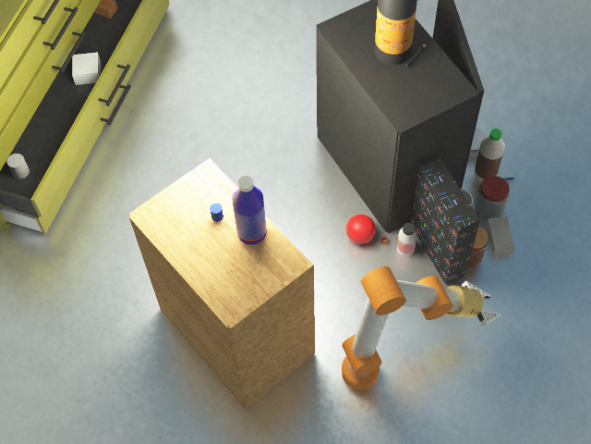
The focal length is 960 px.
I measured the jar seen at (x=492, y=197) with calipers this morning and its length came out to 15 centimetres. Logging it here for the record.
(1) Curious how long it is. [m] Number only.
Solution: 0.15
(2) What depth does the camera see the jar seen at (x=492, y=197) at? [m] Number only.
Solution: 3.28
